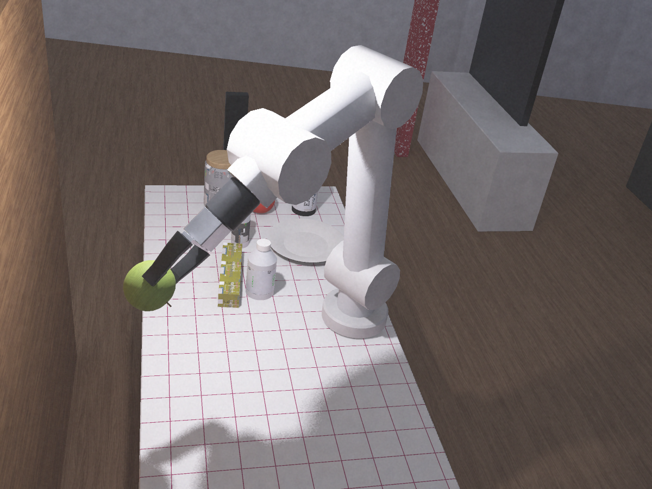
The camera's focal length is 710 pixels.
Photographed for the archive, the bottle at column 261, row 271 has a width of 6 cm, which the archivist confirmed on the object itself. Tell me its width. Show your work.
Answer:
Physical size ≈ 6.0 cm (given)
No estimate is needed, so the answer is 6.0 cm.
